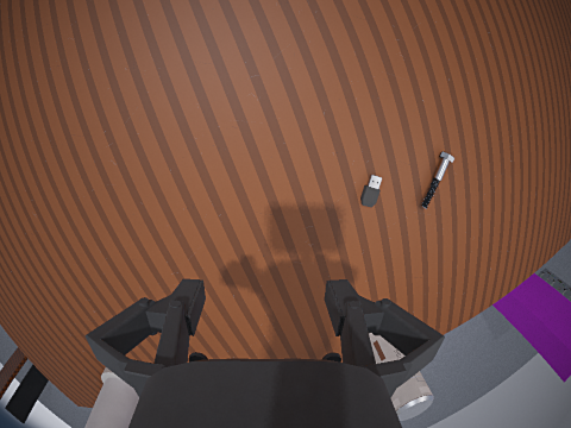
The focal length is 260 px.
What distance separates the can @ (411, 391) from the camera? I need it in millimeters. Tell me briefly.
Looks like 214 mm.
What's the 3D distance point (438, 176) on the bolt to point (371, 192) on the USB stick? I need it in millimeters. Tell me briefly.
82 mm
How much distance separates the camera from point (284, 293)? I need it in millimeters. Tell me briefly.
Close to 289 mm.
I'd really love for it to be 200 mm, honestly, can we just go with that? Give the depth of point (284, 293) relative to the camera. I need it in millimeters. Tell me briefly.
About 289 mm.
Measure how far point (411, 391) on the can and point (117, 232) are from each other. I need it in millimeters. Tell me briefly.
Looks like 366 mm.
